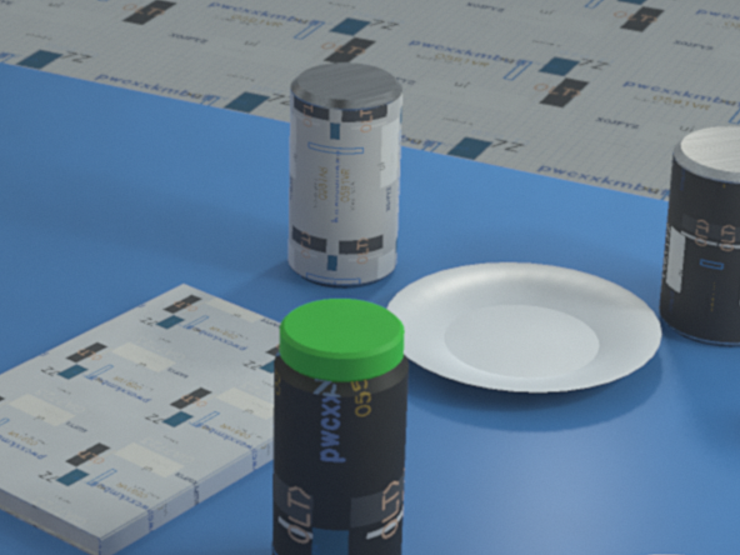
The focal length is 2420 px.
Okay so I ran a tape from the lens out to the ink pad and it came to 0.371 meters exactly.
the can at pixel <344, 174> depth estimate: 1.411 meters
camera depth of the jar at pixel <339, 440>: 1.097 meters
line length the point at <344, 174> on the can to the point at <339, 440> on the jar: 0.341 meters
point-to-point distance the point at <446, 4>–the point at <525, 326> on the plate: 2.503 meters
